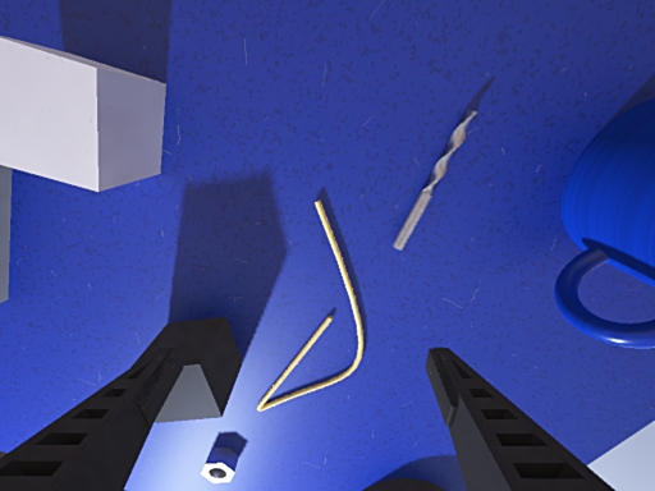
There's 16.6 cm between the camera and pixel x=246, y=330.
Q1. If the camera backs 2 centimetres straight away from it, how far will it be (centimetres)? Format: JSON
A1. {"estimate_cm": 18.6}

